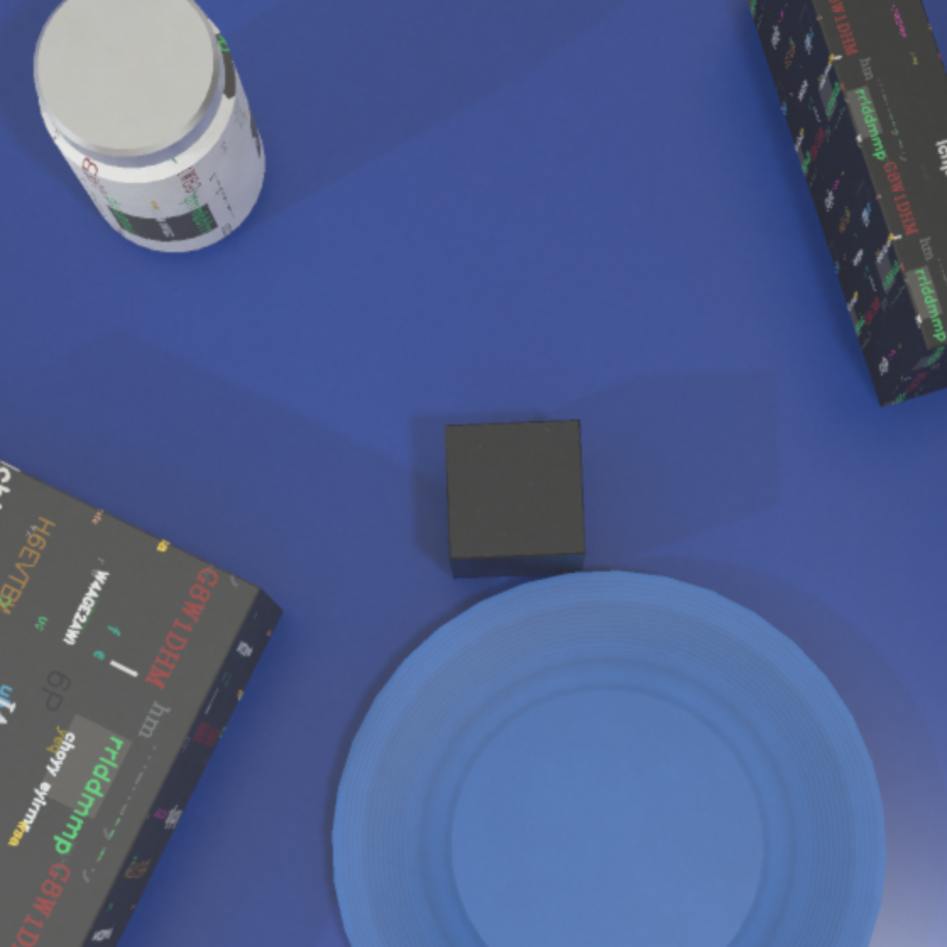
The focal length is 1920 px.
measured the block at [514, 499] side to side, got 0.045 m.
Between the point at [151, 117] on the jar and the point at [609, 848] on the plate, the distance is 0.285 m.
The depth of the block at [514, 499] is 0.638 m.
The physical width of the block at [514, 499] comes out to 0.045 m.
